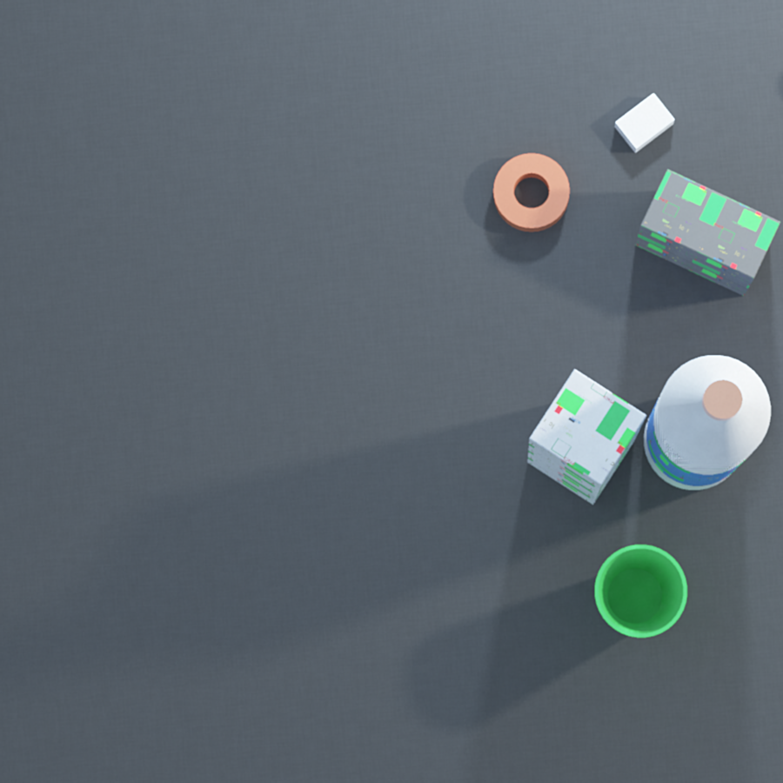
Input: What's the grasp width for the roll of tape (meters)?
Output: 0.07 m
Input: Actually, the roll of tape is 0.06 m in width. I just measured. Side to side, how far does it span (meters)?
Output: 0.06 m
